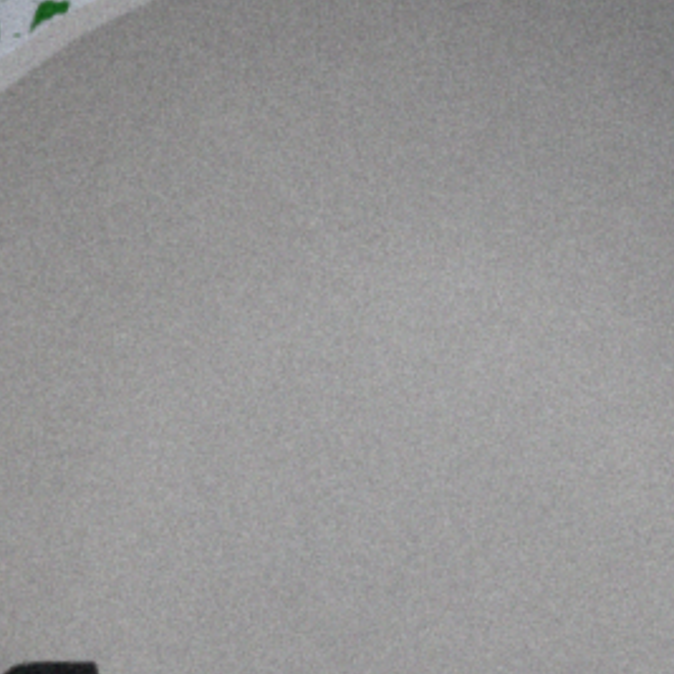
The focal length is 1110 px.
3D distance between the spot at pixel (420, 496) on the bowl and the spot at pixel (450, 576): 0.01 metres
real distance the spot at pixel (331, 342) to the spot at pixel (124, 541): 0.04 metres
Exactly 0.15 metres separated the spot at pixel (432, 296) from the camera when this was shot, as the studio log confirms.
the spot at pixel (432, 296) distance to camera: 0.15 metres
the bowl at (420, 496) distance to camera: 0.14 metres
